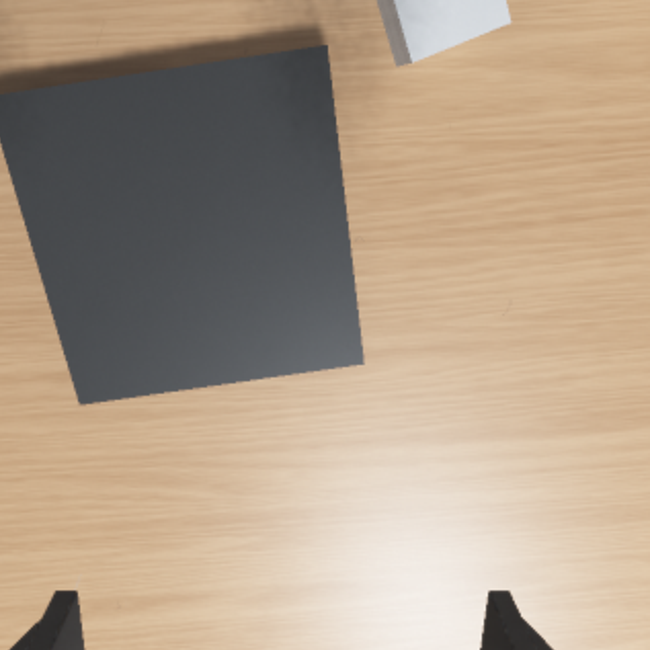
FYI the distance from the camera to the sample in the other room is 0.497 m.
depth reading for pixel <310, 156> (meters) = 0.209
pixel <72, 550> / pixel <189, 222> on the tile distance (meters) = 0.138
